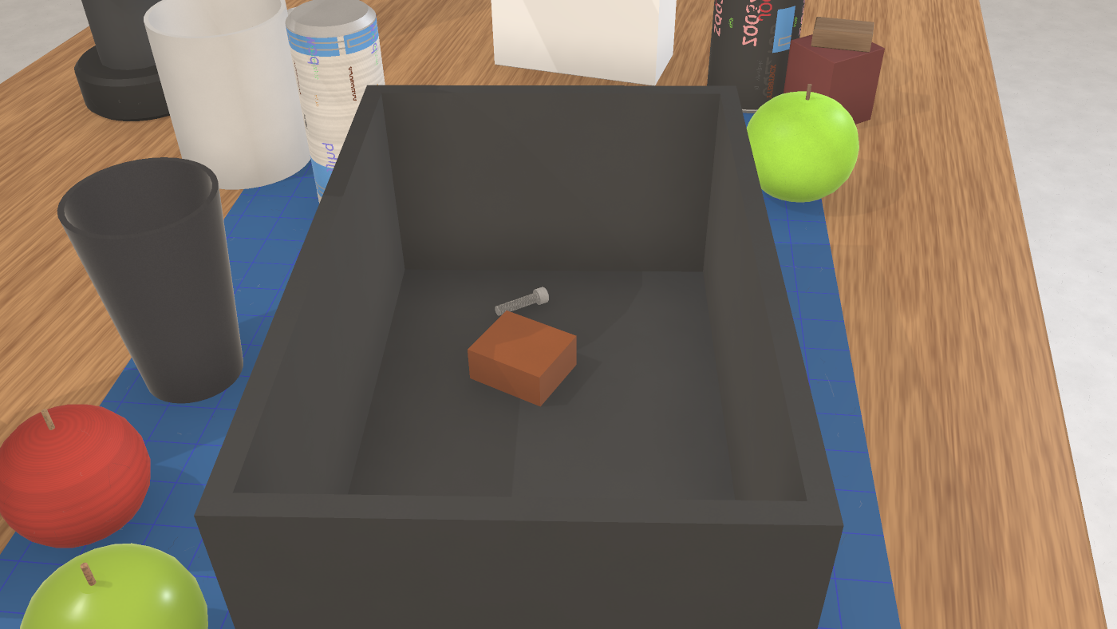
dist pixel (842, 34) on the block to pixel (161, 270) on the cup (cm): 49
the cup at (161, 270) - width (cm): 6
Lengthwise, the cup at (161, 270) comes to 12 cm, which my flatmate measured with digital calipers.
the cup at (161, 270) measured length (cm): 12
